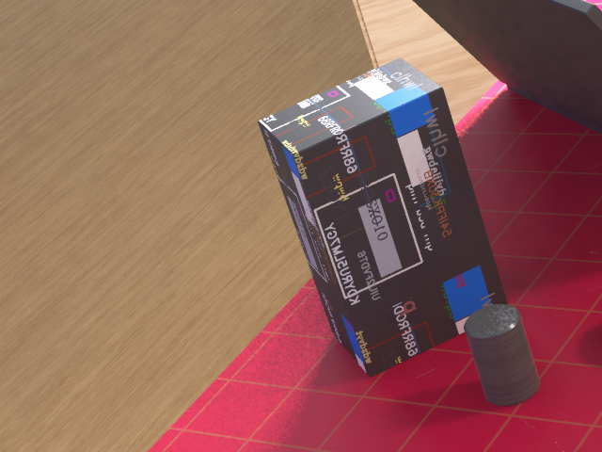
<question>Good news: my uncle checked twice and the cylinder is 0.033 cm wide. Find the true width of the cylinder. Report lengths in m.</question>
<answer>It looks closer to 0.033 m, so I'd double-check that 0.033 cm.</answer>
